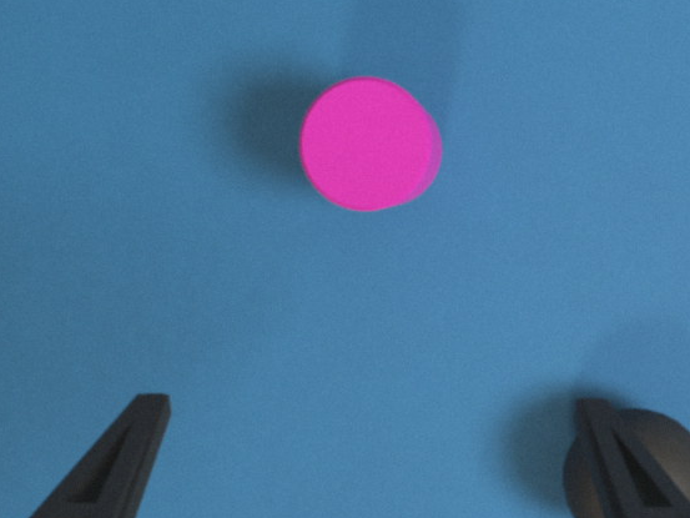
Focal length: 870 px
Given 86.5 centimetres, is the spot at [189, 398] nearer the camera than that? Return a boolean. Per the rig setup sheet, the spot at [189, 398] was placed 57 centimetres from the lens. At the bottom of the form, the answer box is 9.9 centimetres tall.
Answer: True
